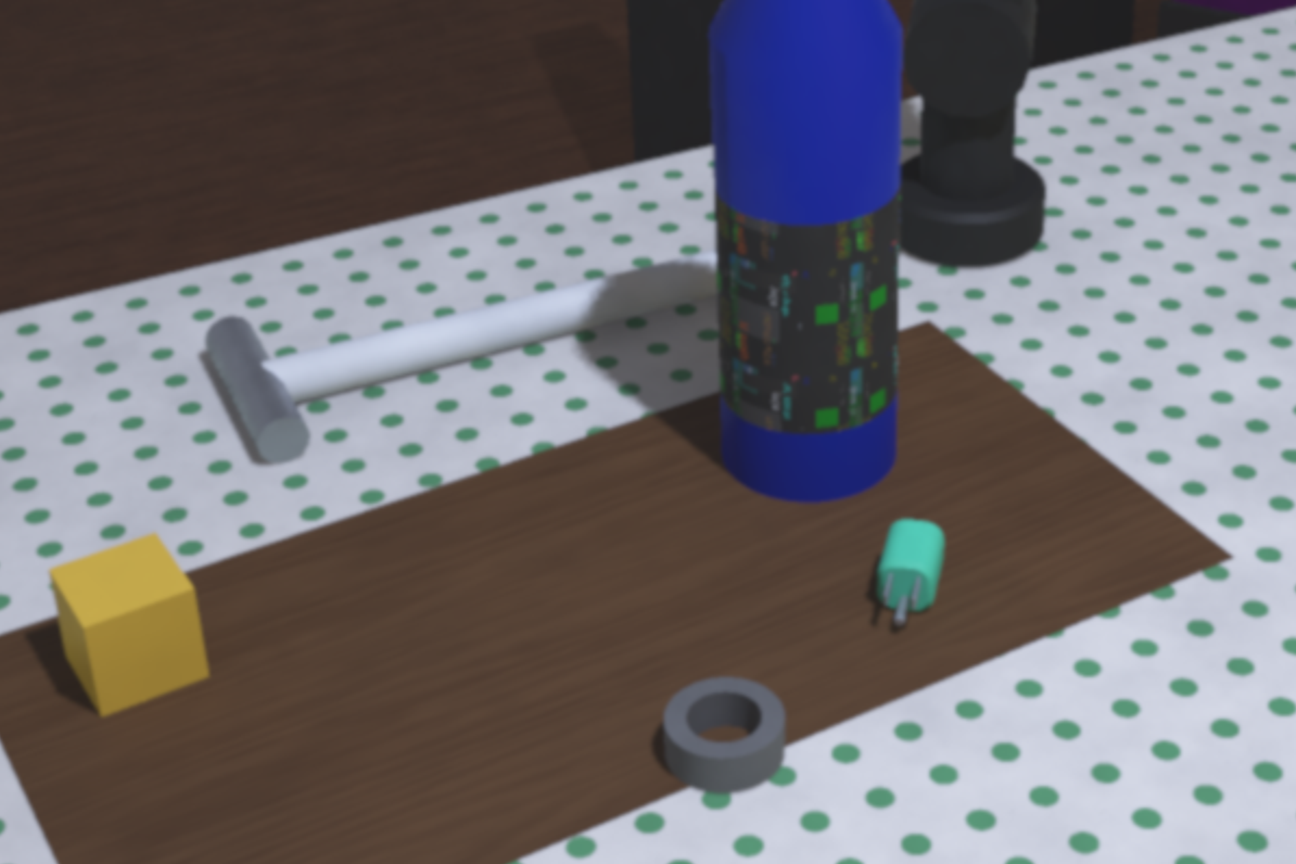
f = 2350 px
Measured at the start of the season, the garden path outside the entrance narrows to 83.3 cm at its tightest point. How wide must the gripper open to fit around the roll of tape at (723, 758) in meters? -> 0.05
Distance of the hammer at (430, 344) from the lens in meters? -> 1.244
